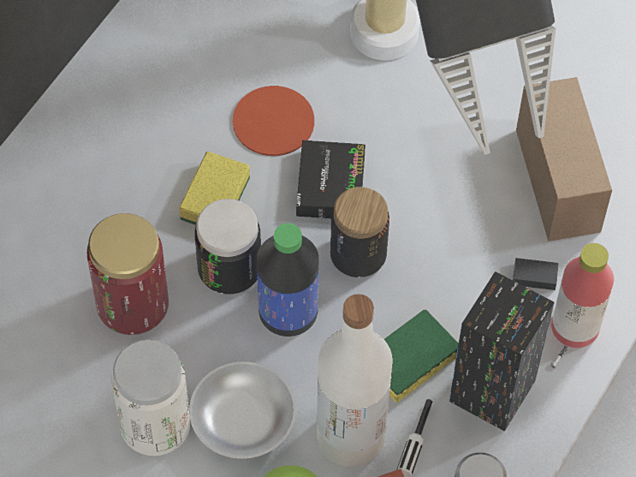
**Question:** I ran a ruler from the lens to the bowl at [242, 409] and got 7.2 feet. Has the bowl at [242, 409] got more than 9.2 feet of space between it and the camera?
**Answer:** No.

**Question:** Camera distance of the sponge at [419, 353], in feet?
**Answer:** 7.2

